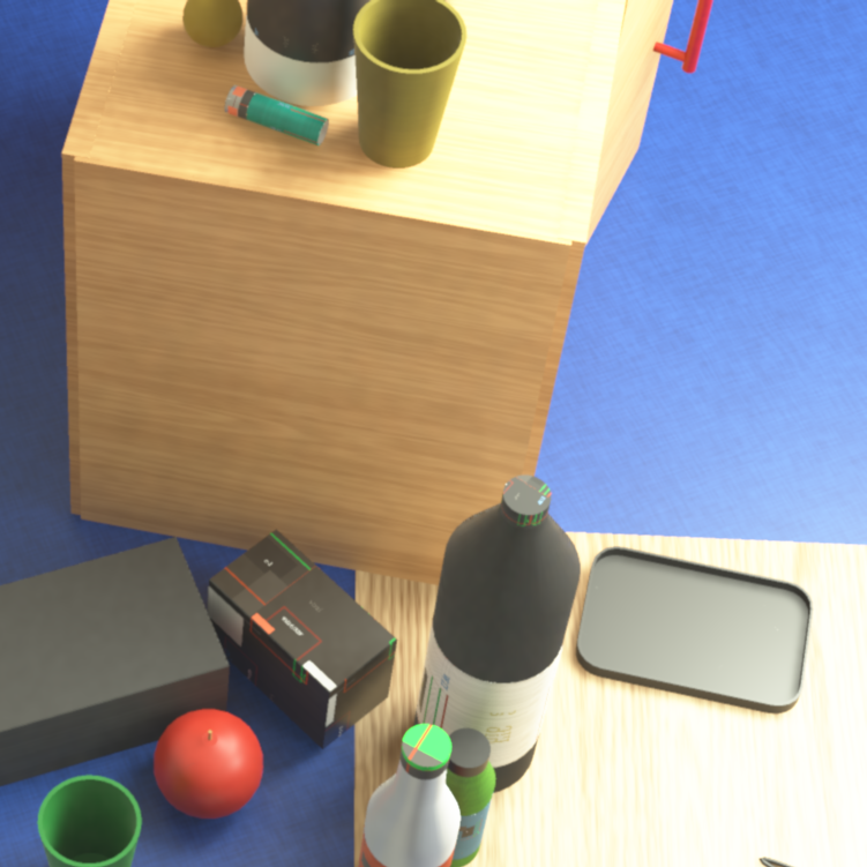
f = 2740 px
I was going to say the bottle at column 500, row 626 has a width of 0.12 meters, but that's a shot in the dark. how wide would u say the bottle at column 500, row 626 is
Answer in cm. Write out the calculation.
Depth ≈ 178.8 cm
Edges: (433, 614), (561, 646)
Size in pixels = √((561 - 433)² + (646 - 614)²) = 132 px
Actual size = depth · size in pixels / focal length = 178.8 · 132 / 2740 = 8.6 cm
